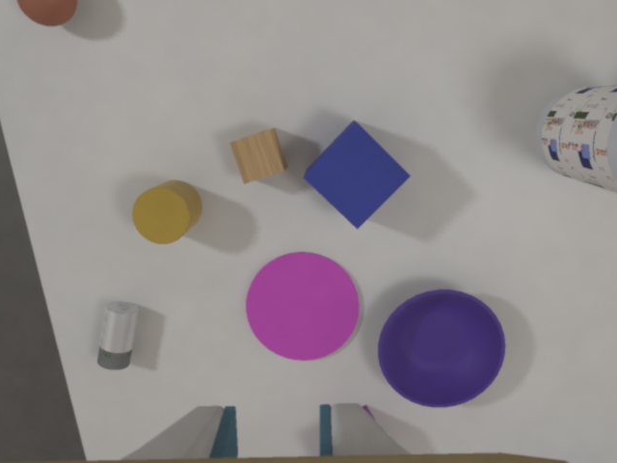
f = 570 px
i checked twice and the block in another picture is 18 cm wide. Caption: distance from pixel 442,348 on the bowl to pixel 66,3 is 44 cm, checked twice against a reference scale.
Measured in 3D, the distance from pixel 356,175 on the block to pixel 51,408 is 145 cm.
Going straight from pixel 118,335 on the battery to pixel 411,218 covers 29 cm.
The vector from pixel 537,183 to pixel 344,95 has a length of 19 cm.
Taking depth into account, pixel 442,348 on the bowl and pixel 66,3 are 44 cm apart.
